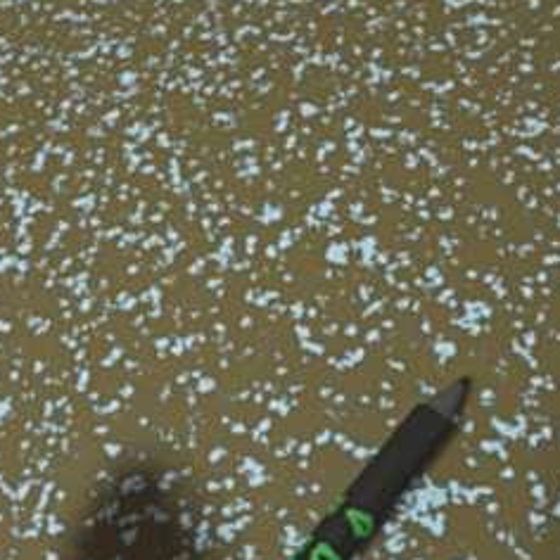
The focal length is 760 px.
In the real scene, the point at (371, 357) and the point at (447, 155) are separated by 0.059 m, point to point.
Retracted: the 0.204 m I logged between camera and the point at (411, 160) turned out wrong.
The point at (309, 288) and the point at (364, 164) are 0.039 m apart.
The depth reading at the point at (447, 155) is 0.188 m.
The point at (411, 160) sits 0.189 m from the camera.
